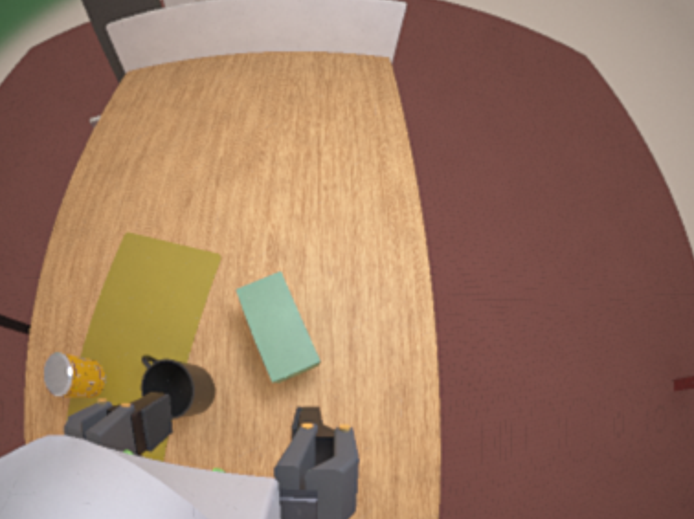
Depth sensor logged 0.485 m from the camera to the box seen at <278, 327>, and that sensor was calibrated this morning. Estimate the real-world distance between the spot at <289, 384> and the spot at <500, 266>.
1.731 m
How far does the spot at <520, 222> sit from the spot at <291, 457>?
2.347 m
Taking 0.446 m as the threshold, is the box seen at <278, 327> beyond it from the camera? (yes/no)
yes
